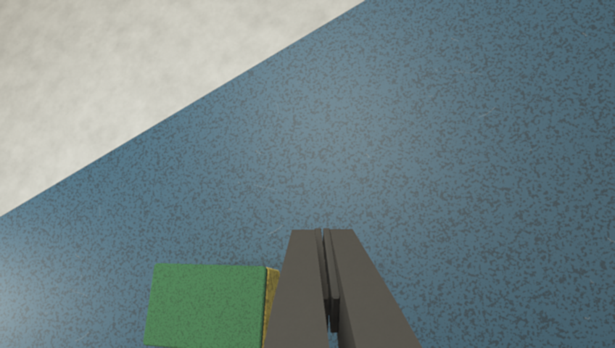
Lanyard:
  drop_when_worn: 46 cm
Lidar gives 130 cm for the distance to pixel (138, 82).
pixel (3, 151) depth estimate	136 cm
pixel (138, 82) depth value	130 cm
